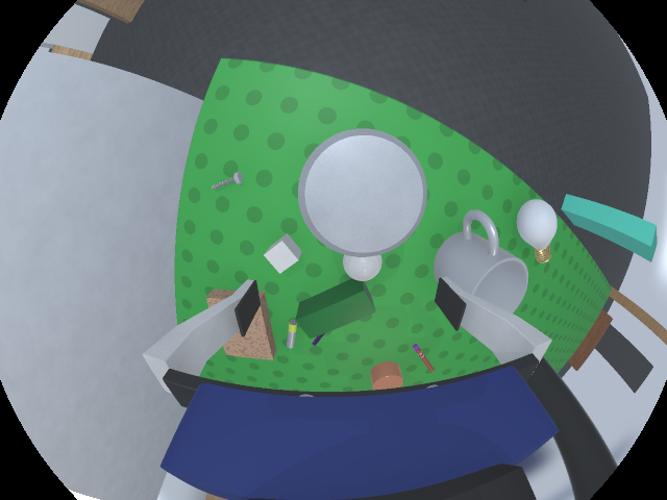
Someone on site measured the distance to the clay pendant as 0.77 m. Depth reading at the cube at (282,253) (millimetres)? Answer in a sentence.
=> It's 216 millimeters away.
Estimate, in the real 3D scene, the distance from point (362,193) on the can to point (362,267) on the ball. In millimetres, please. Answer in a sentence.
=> That's roughly 113 millimeters.
